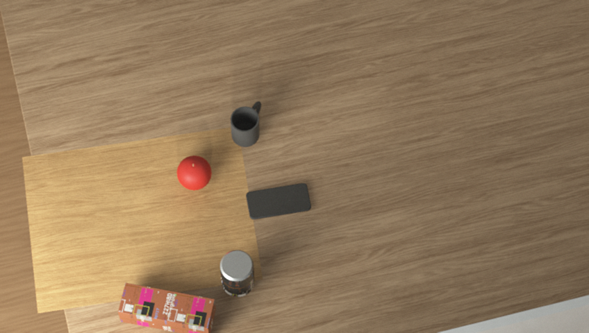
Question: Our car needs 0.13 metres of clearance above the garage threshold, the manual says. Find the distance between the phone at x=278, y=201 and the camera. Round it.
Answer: 3.7 metres

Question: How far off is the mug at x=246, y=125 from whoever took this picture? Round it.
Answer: 3.8 metres

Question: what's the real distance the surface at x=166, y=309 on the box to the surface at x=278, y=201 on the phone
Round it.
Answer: 0.4 metres

